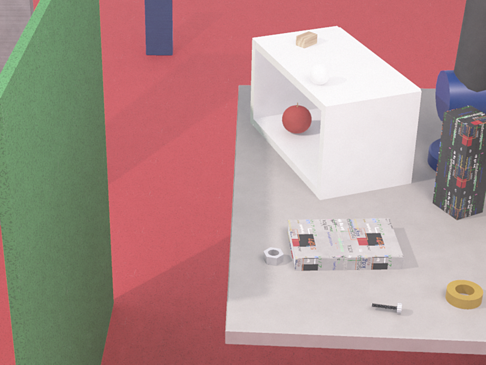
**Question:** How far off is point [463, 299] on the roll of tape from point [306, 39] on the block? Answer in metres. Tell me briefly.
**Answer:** 0.72 meters or so.

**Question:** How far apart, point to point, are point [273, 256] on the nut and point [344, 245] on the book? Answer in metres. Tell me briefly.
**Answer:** Roughly 0.13 meters.

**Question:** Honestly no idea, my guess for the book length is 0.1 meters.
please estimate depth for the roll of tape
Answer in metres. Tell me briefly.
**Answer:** Maybe 1.77 meters.

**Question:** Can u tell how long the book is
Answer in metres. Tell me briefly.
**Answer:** Somewhere around 0.2 meters.

